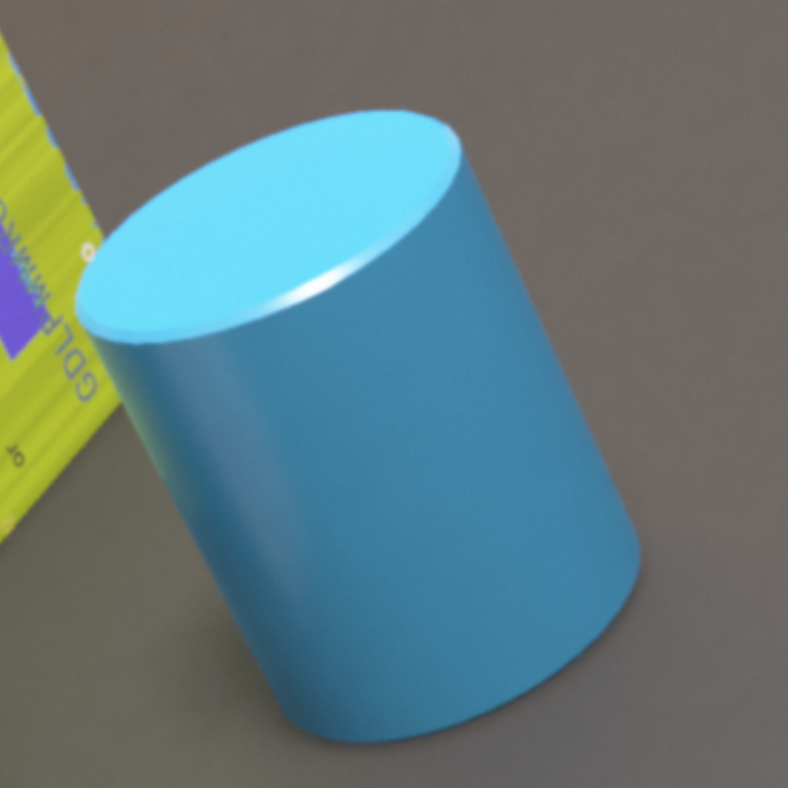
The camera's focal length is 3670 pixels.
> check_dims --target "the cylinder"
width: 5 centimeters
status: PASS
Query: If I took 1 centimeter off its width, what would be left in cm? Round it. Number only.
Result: 4
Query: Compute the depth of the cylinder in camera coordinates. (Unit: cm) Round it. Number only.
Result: 44
